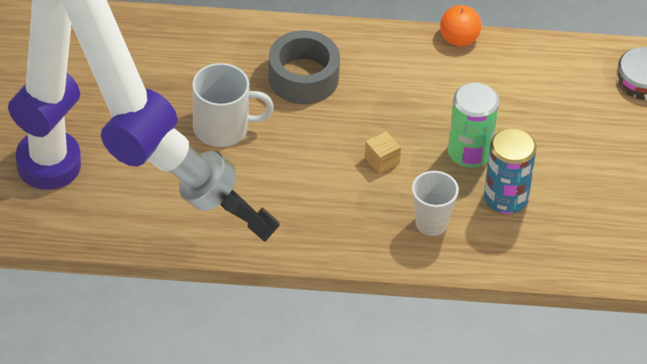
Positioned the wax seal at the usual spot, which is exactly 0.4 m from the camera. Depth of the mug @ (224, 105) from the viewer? It's 3.78 m away.
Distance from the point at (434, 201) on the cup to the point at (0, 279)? I get 1.3 m.
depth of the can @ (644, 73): The depth is 3.92 m.
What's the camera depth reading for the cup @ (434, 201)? Looks like 3.77 m.
